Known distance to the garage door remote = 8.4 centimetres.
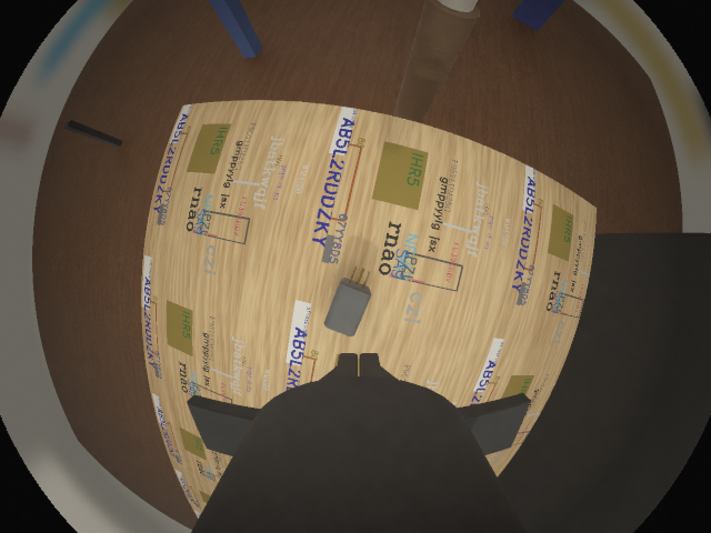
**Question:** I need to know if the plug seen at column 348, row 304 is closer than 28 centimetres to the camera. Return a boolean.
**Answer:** True

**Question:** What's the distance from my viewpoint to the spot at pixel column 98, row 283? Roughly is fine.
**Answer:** 104 centimetres.

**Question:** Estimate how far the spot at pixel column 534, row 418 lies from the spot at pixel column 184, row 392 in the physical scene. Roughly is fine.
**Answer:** 54 centimetres.

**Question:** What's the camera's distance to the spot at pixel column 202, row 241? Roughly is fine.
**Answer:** 24 centimetres.

